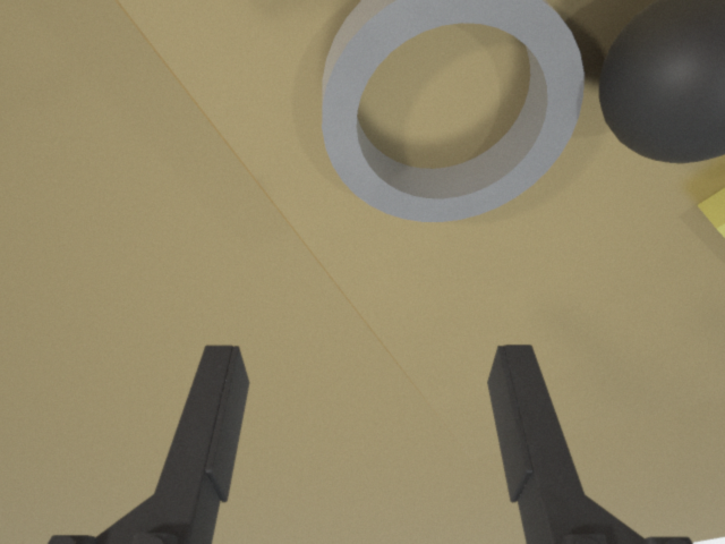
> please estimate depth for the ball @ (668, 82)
About 16.9cm.
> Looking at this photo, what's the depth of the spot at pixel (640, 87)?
About 17.6cm.
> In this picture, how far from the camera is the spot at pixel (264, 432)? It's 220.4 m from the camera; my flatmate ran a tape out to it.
About 220.4cm, going by the photo. Is 220.4 m a typo?
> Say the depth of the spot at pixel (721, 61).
About 16.1cm.
